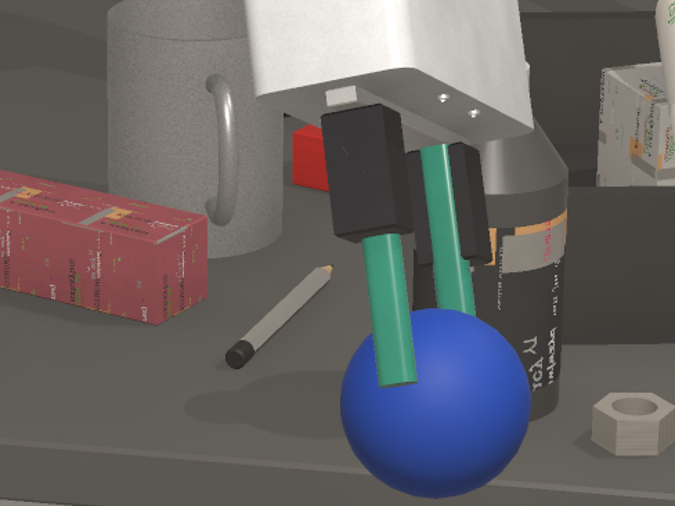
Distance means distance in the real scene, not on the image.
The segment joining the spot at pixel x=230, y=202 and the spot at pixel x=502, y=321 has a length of 22 cm.
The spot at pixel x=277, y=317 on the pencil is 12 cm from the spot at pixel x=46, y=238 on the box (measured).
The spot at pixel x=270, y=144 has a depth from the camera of 174 cm.
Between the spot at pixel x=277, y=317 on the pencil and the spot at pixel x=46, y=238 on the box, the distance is 12 cm.
